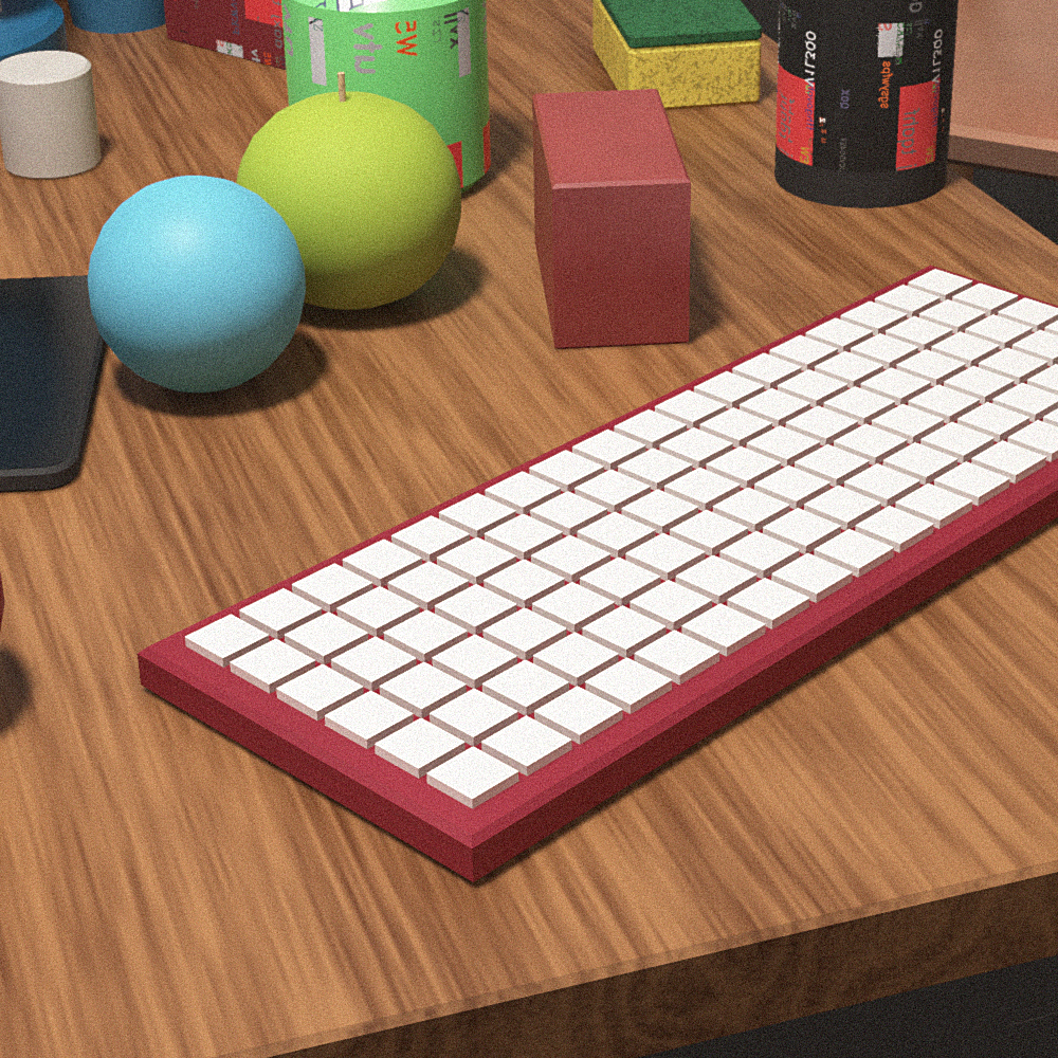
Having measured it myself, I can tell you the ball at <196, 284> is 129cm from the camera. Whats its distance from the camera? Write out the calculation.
Depth ~ 129.0 cm (your figure)
So the depth is 129.0 cm.
